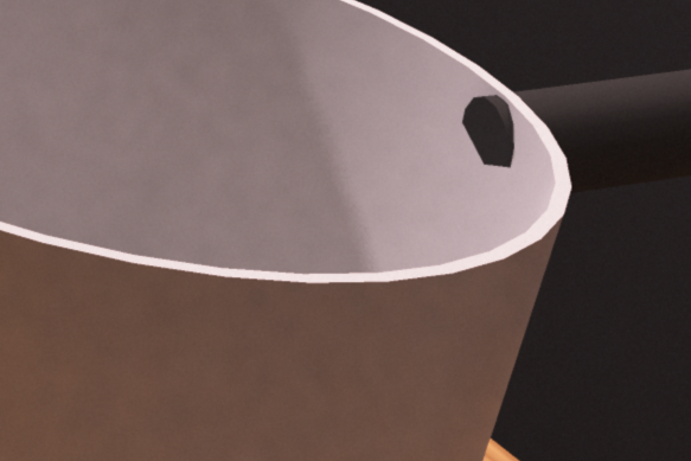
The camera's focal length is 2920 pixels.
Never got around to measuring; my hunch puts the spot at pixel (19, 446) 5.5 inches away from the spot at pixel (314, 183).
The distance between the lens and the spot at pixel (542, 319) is 43.6 inches.
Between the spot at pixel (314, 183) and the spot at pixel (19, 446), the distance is 6.2 inches.
